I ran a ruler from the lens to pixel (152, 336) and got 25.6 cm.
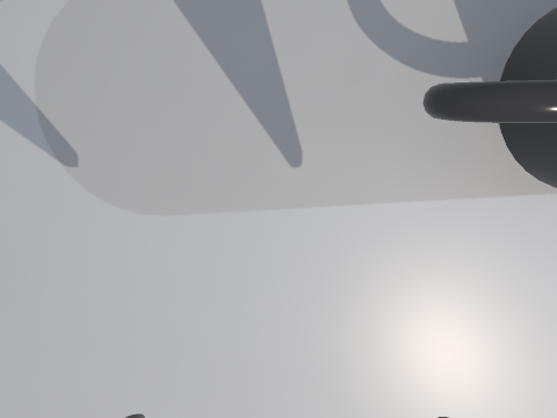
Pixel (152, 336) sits 25.6 cm from the camera.
